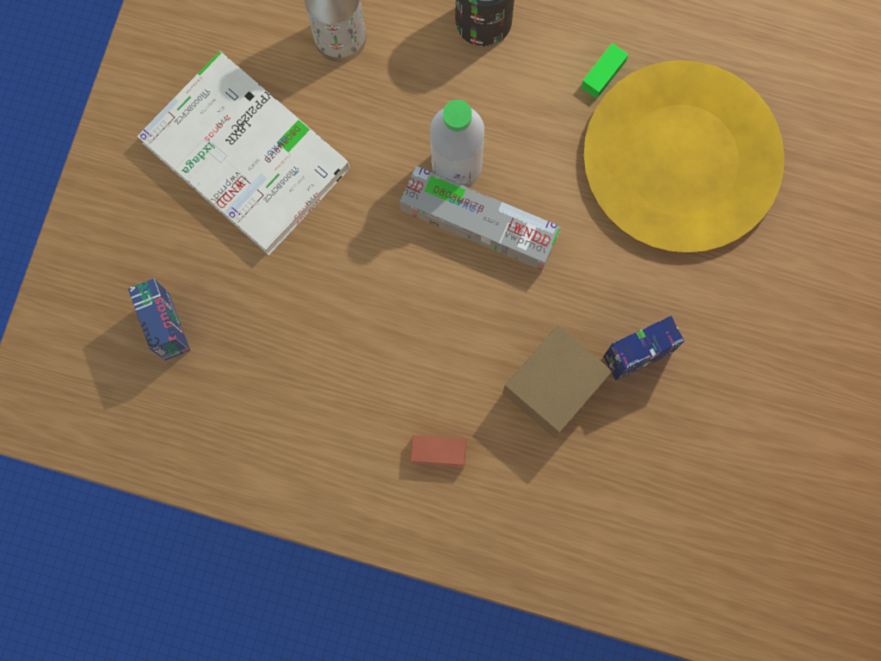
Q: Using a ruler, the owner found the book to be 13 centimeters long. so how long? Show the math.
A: Physical span = 13.0 cm (as stated)
So the length is 13.0 cm.
